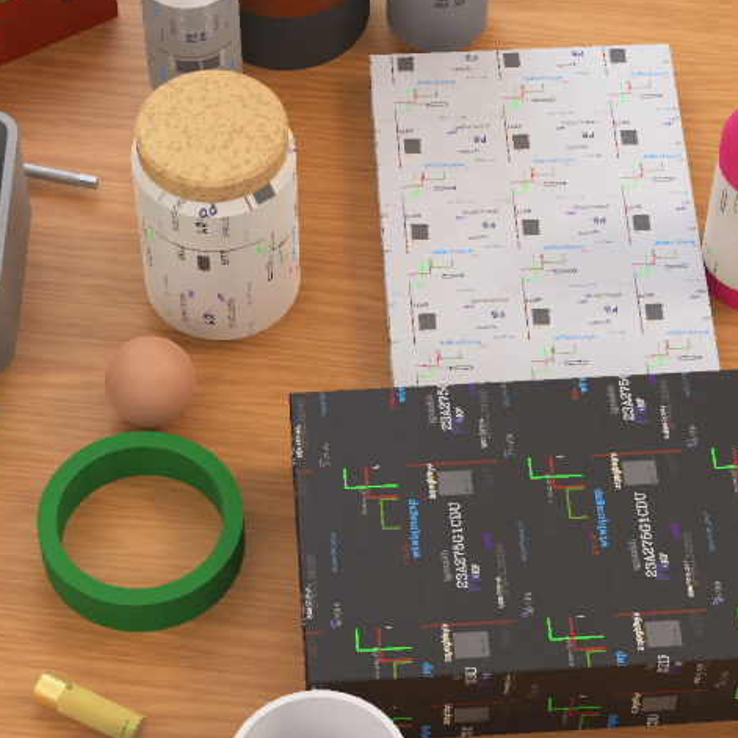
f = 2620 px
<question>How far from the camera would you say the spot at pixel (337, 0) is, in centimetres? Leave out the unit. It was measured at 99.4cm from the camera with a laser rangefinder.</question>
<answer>99.4</answer>
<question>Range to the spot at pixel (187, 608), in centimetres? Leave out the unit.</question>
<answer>86.7</answer>
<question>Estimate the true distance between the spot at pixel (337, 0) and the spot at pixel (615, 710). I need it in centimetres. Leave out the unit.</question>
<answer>30.6</answer>
